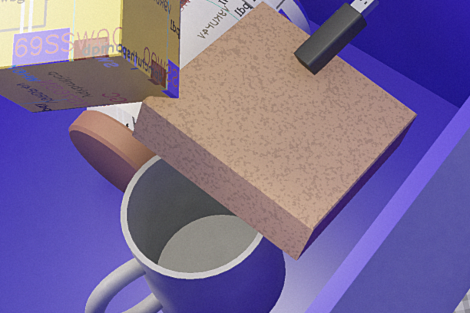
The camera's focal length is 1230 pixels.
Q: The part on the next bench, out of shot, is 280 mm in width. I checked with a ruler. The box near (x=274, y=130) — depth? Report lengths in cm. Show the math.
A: Actual size ≈ 10.5 cm
Edge pixels: (190, 61), (359, 190)
Size in pixels = sqrt((359 - 190)^2 + (190 - 61)^2) = 213 px
Distance = focal length * actual size / size in pixels = 1230 * 10.5 / 213 = 60.6 cm
